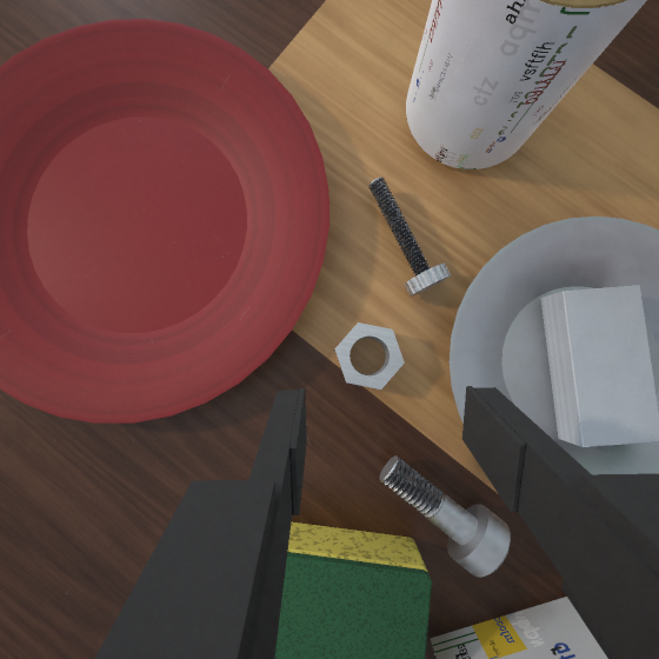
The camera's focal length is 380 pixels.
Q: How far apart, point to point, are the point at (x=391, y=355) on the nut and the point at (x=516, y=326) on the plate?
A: 7.4cm.
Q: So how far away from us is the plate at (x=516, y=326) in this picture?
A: 21.1cm.
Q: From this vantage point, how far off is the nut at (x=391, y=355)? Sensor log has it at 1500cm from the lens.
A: That 1500cm doesn't fit this picture. I'd estimate 19.8cm.
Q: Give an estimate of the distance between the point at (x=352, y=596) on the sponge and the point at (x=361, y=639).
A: 1.9cm.
